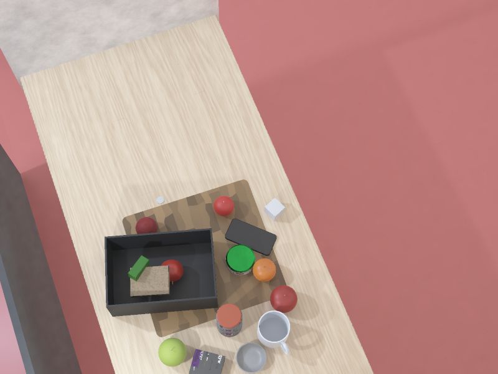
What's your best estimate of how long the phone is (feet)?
0.5 ft.
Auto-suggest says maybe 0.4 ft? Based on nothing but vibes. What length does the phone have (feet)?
0.5 ft.
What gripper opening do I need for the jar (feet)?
0.2 ft.
